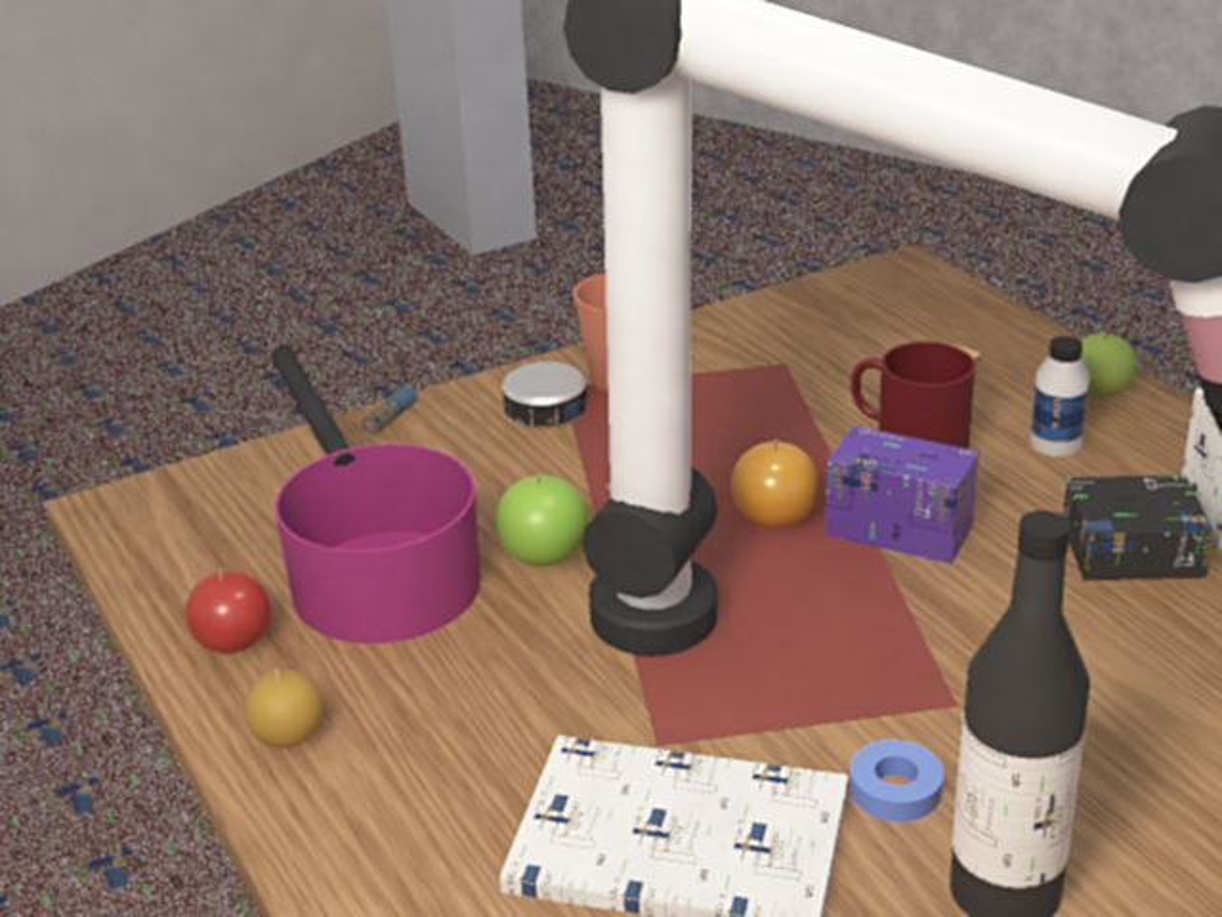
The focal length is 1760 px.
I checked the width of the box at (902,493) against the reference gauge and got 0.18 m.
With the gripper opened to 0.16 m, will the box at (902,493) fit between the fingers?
No.
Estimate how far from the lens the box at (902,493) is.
2.09 m.
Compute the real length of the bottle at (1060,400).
0.16 m.
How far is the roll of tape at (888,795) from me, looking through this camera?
1.74 m.
